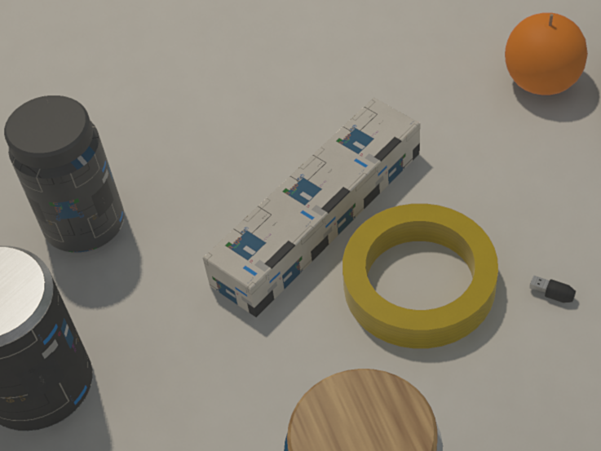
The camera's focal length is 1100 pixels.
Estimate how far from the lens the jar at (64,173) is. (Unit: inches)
28.6 inches.
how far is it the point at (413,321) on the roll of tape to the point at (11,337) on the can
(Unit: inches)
10 inches or so.
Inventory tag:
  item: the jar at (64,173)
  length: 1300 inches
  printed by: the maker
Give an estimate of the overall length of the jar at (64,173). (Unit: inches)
Roughly 4.5 inches. The 1300 inches figure must have the wrong number or unit.
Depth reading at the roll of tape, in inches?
Depth: 29 inches.
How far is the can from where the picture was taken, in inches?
About 24.9 inches.
